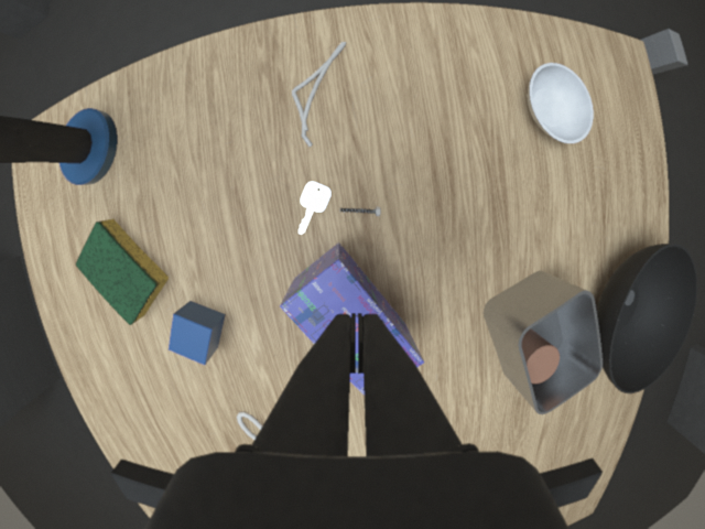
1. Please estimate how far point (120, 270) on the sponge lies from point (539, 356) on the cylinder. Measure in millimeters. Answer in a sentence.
Between point (120, 270) on the sponge and point (539, 356) on the cylinder, the distance is 446 millimetres.
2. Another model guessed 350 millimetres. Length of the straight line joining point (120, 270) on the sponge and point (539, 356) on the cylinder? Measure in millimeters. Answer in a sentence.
The direct distance between point (120, 270) on the sponge and point (539, 356) on the cylinder works out to 446 millimetres.
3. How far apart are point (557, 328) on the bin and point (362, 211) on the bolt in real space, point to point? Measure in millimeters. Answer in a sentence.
A string stretched from point (557, 328) on the bin to point (362, 211) on the bolt would measure 282 millimetres.
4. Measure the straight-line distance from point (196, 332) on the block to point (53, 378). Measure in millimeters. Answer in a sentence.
In the real scene, point (196, 332) on the block and point (53, 378) are separated by 1769 millimetres, point to point.
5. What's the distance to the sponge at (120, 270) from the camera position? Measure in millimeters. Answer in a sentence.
The camera depth at the sponge at (120, 270) is 283 millimetres.
